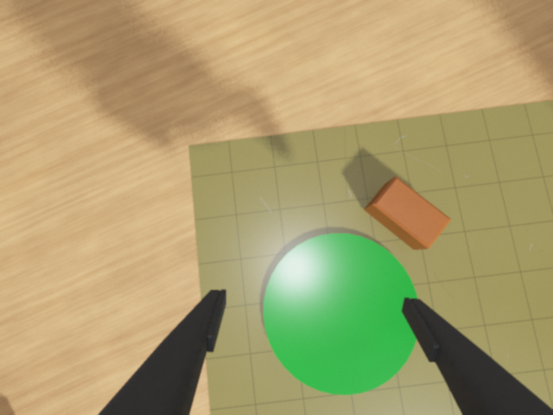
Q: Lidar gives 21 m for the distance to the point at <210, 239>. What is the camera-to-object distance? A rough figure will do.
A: It looks closer to 21 cm, so I'd double-check that 21 m.
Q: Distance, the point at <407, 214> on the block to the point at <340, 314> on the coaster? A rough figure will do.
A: About 7 cm.
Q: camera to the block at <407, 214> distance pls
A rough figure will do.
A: About 18 cm from the camera.
